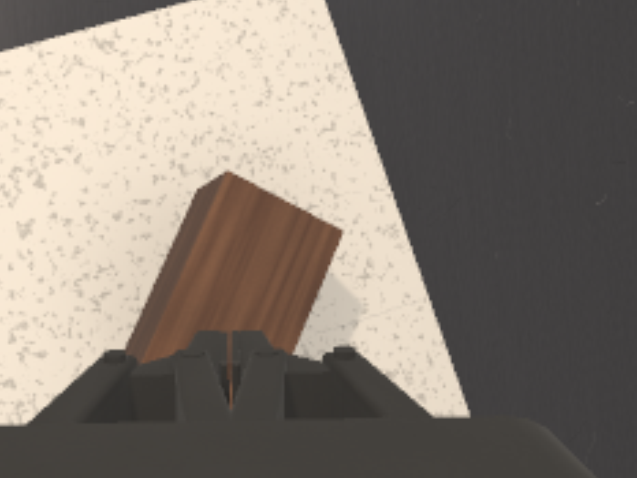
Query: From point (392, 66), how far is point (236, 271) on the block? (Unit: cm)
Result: 10.9 cm
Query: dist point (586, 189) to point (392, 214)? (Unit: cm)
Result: 8.6 cm
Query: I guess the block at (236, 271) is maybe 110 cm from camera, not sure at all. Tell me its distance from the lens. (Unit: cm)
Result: 20 cm
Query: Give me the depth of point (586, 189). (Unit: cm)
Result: 29.8 cm
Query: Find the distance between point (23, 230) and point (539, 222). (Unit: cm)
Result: 18.7 cm
